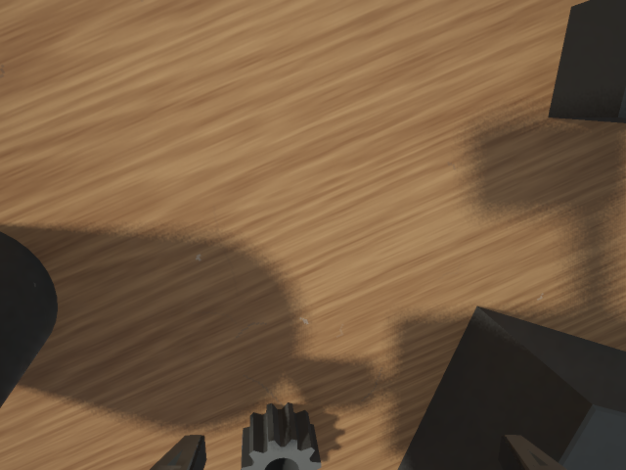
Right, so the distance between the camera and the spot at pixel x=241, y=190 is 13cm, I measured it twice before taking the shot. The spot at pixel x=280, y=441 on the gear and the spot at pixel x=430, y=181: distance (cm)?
10.2
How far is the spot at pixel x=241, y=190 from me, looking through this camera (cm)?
13
